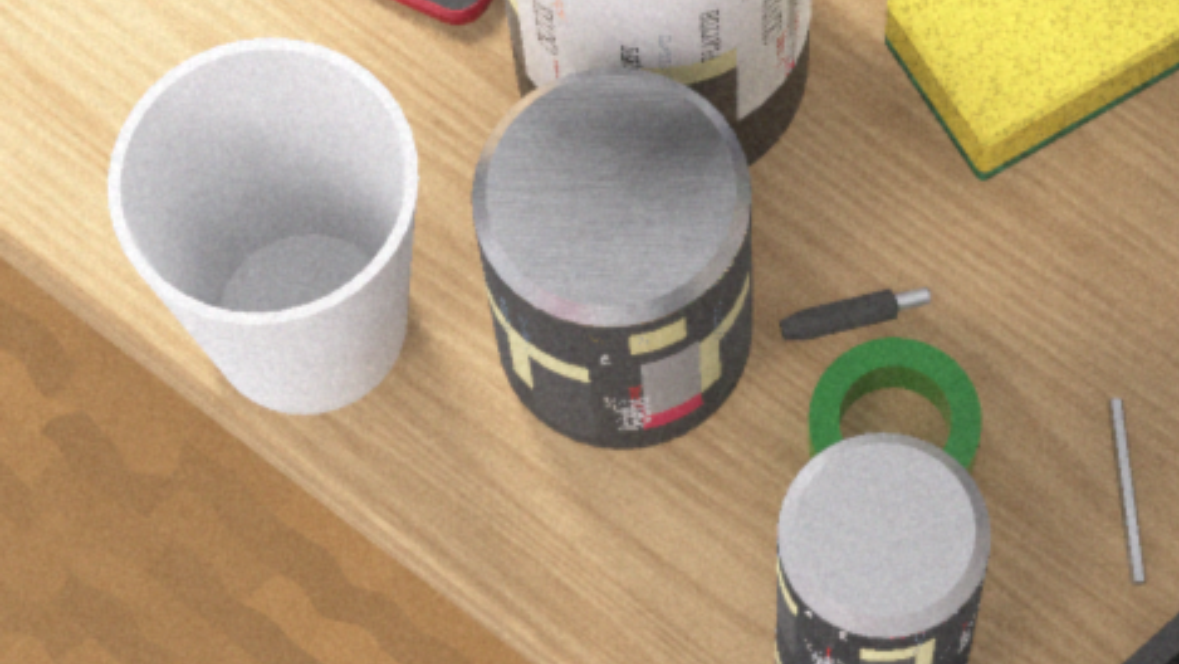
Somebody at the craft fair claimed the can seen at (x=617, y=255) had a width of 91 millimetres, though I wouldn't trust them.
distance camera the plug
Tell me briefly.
Estimated at 1092 millimetres.
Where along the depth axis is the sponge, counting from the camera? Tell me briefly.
The depth is 1104 millimetres.
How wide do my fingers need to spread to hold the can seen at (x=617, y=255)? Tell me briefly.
Approximately 71 millimetres.
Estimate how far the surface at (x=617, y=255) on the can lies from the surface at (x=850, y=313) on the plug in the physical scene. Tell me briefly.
I get 121 millimetres.
